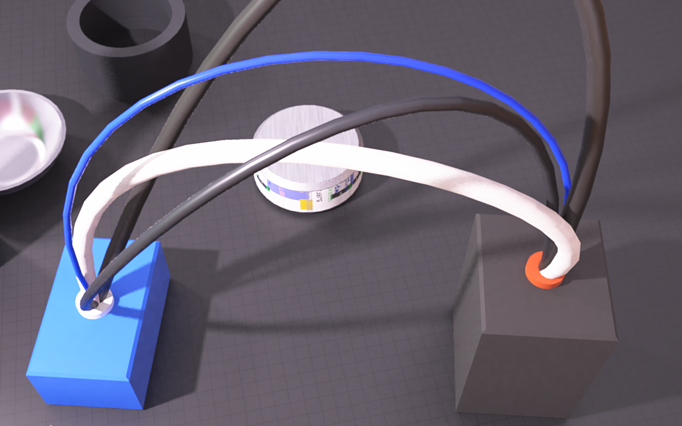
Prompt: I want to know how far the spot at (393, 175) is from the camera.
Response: 378 mm.

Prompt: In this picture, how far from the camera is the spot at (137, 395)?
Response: 512 mm.

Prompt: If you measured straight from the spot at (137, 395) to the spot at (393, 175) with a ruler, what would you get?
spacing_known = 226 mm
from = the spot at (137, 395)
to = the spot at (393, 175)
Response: 226 mm.

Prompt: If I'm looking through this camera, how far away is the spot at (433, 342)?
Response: 522 mm.

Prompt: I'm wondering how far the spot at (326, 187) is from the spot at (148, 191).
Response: 155 mm.

